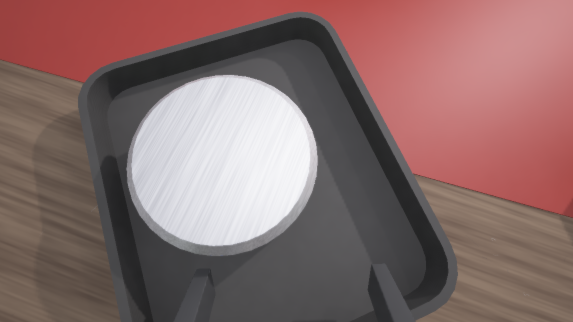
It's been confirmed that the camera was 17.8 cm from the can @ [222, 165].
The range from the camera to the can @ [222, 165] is 17.8 cm.
